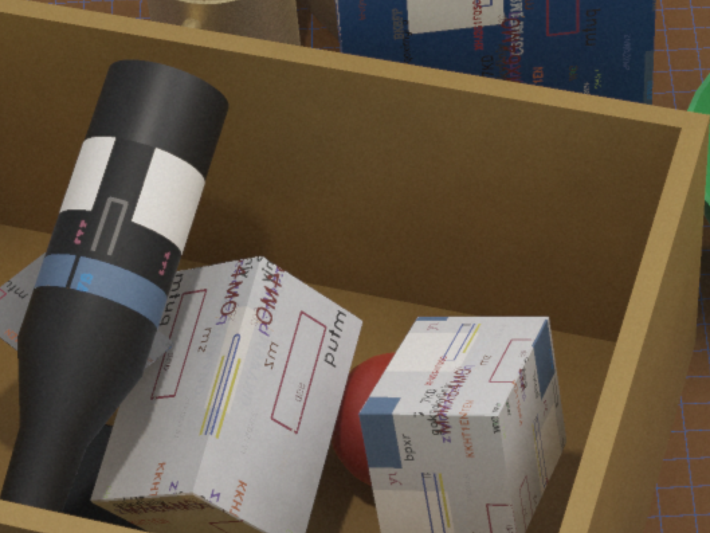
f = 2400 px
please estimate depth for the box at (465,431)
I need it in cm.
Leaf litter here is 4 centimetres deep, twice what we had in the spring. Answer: 103.8
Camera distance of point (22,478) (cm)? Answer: 107.7
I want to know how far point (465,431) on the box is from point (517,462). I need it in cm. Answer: 3.3
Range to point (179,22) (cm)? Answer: 133.8
